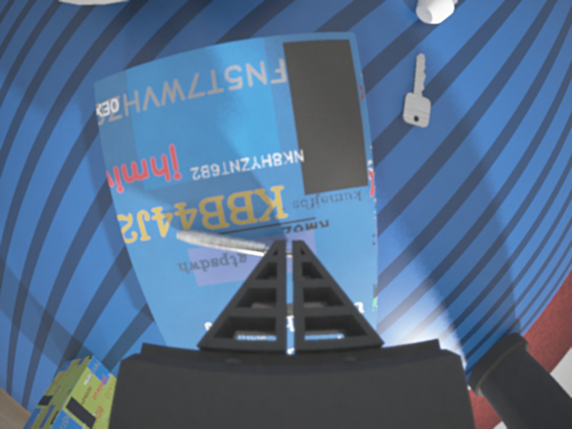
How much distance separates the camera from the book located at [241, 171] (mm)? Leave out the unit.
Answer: 114
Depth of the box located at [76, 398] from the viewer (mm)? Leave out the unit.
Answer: 123
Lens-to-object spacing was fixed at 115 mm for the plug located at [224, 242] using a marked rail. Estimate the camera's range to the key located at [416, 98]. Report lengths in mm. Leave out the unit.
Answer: 133
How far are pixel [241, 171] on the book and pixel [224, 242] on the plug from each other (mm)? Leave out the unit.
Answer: 32
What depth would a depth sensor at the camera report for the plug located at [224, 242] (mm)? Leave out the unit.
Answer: 115
